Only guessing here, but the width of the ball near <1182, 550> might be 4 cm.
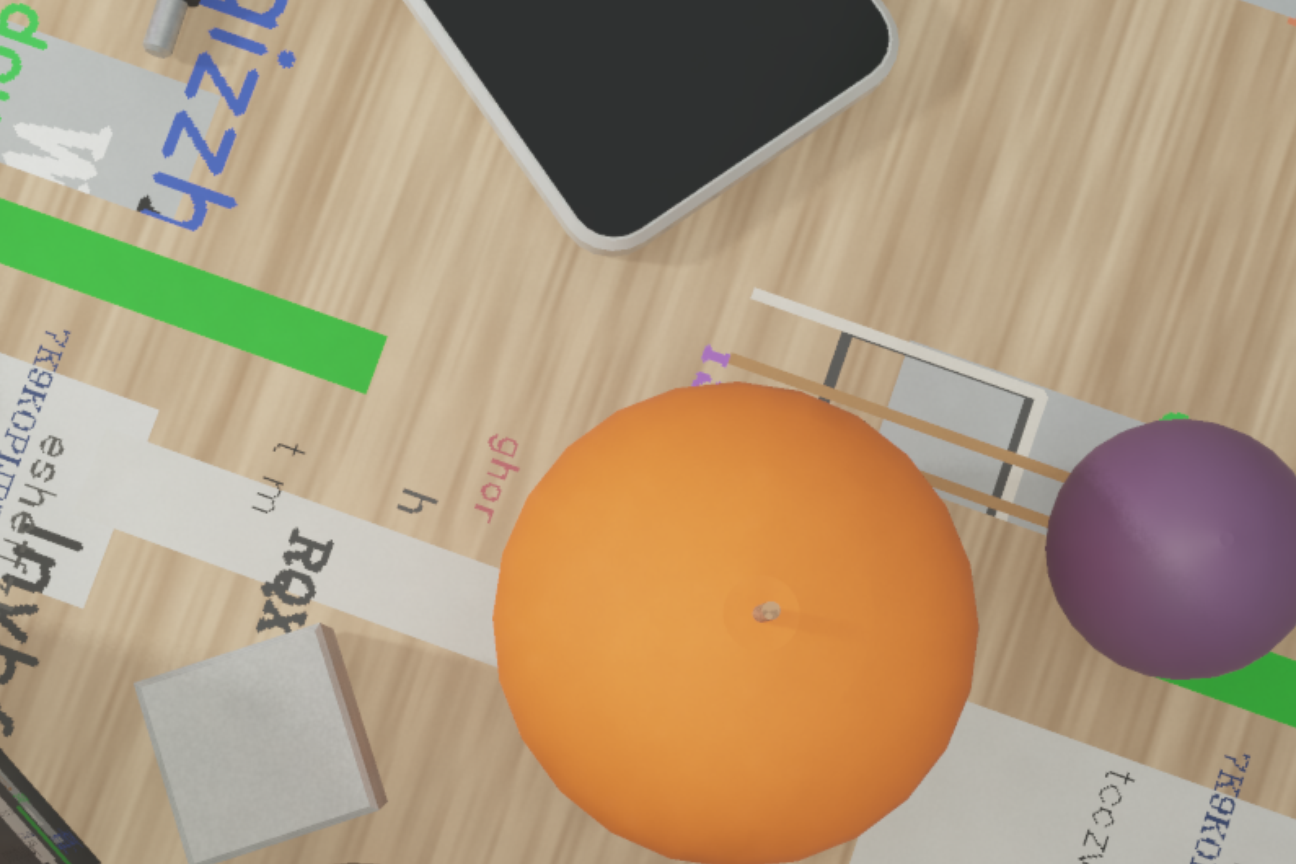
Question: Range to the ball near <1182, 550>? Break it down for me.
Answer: True size ≈ 4.1 cm
Edge pixels: (1088, 454), (1277, 643)
Size in the image = √((1277 - 1088)² + (643 - 454)²) = 267 px
Focal length ≈ 2060 px
Depth = focal length × true size / size in the image = 2060 × 4.1 / 267 = 31.6 cm
